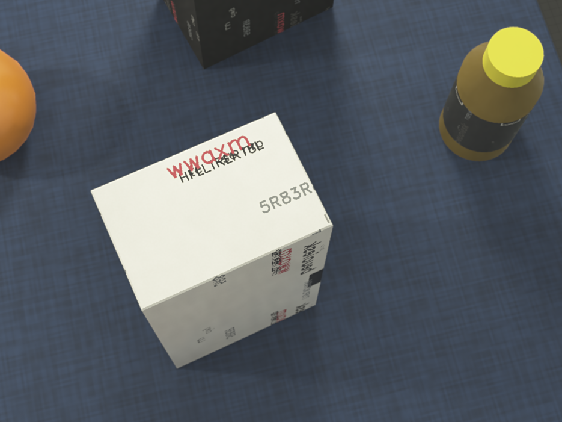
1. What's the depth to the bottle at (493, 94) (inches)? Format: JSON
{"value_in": 20.1}
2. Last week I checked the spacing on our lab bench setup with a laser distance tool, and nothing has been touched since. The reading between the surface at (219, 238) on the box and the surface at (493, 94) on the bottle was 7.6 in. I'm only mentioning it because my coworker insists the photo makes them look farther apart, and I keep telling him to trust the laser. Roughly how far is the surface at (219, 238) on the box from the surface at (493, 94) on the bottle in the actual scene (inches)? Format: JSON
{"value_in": 7.6}
